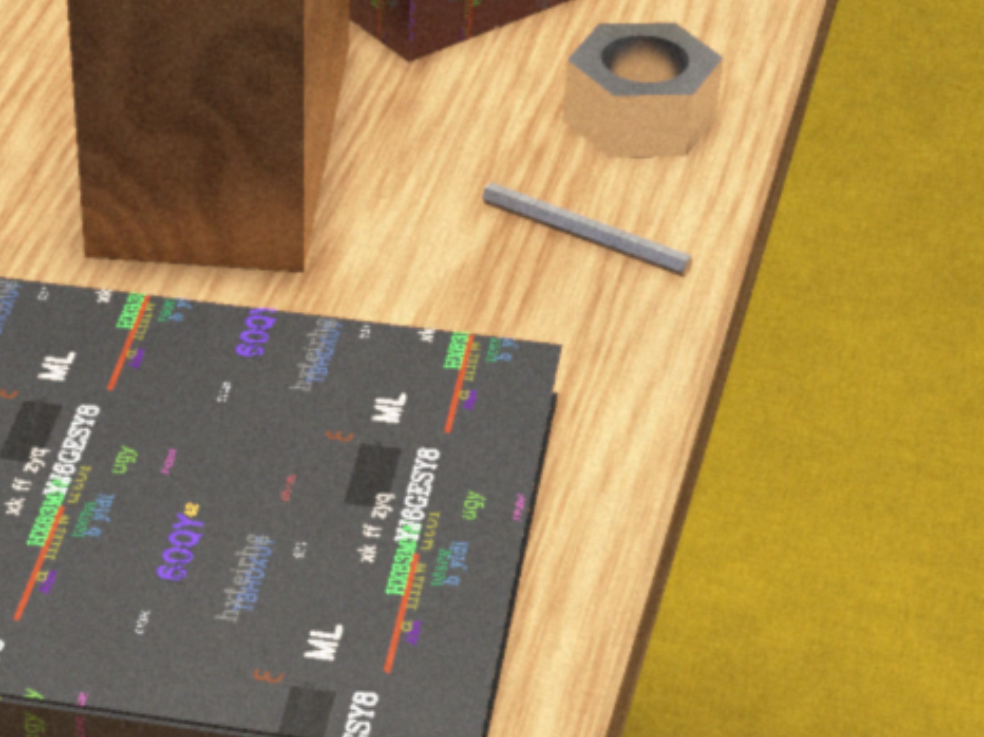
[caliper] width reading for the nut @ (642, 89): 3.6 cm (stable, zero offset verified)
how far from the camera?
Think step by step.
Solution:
Real span = 3.6 cm (your figure)
Edge pixels: (564, 90), (718, 90)
Span in the image = 718 - 564 = 154 px
Focal length ≈ 2620 px
Distance = focal length * real span / span in the image = 2620 * 3.6 / 154 = 61.2 cm
